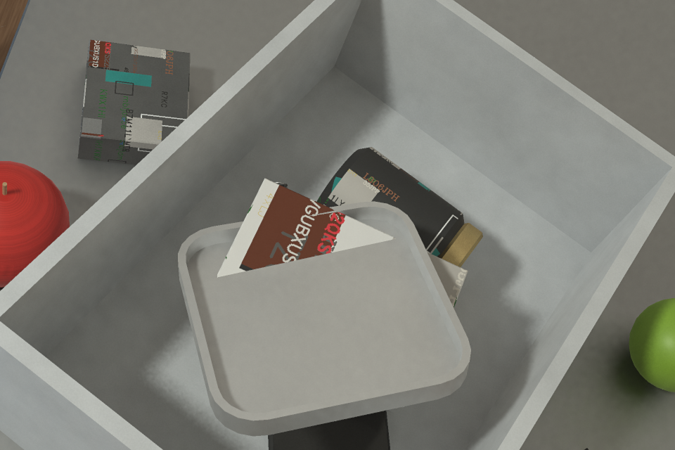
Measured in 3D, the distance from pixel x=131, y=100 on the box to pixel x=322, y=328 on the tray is 24cm.
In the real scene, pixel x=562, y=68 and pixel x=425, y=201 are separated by 26cm, point to point.
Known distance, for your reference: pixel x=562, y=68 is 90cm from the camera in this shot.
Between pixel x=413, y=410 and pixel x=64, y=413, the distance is 25cm.
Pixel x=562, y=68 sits 90cm from the camera.
